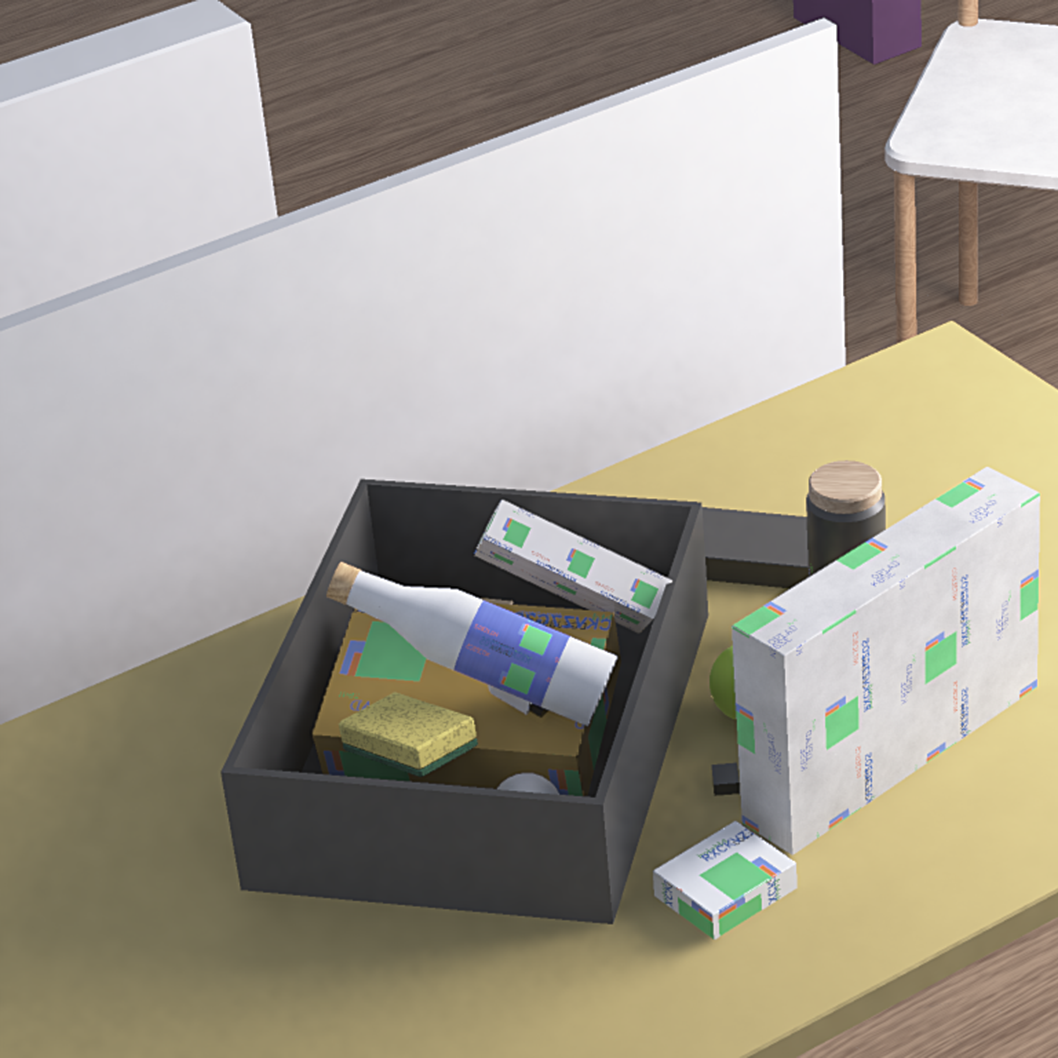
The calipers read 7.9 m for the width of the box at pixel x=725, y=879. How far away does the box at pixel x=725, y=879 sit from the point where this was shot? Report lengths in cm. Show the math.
7.9 m can't be right, so I'll go by the picture.
Physical size ≈ 9.1 cm
Endpoints: (675, 910), (773, 849)
Size in the image = sqrt((773 - 675)^2 + (910 - 849)^2) = 115 px
Focal length ≈ 3290 px
Depth = focal length * physical size / size in the image = 3290 * 9.1 / 115 = 260.3 cm
